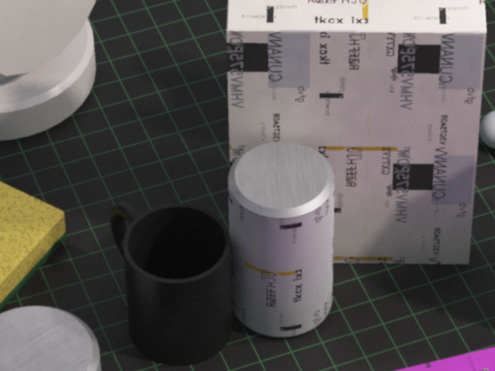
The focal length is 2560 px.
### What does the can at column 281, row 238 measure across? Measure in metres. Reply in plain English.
0.06 meters or so.

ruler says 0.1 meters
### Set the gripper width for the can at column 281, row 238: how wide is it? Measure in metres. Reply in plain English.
Using the given value, 0.1 meters.

